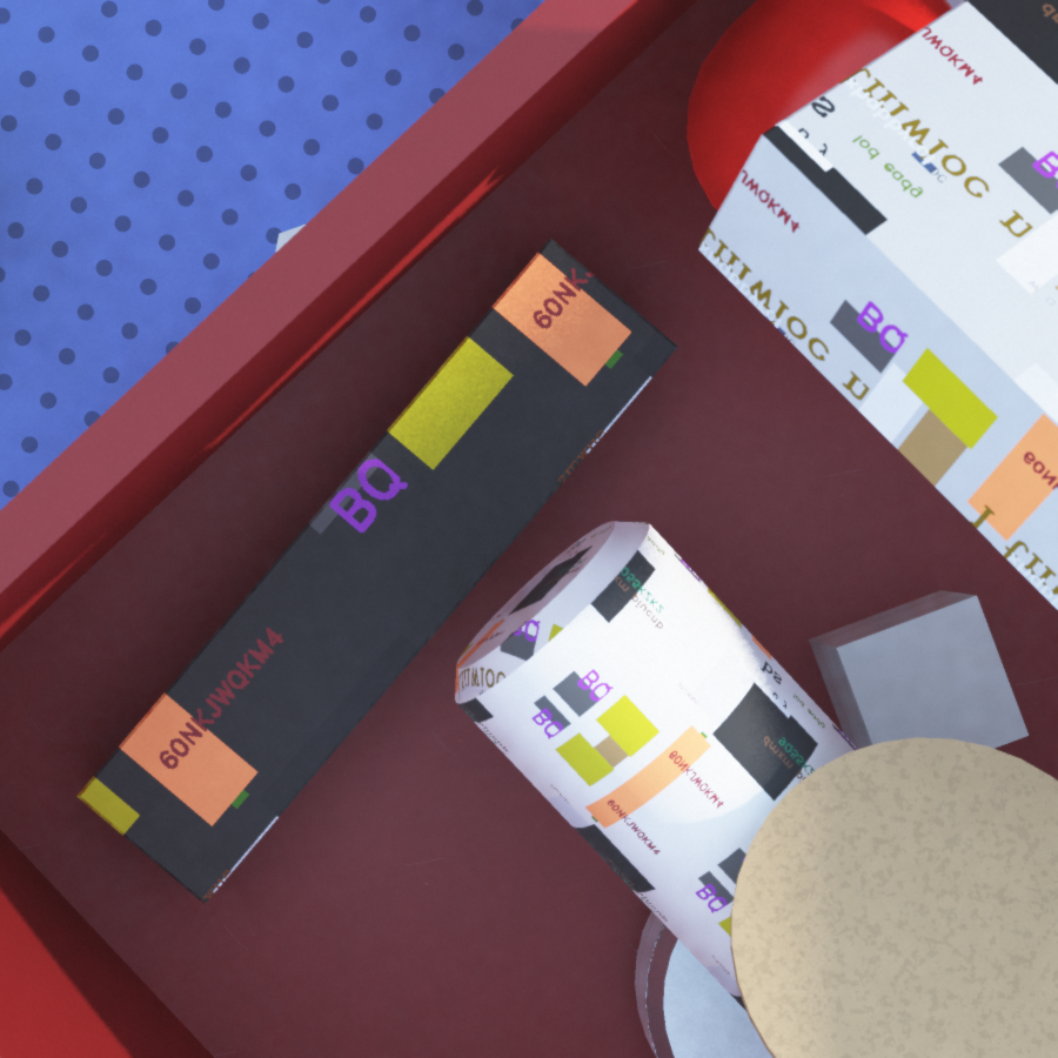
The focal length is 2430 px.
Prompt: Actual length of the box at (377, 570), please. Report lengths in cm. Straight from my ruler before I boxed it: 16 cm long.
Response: 16cm

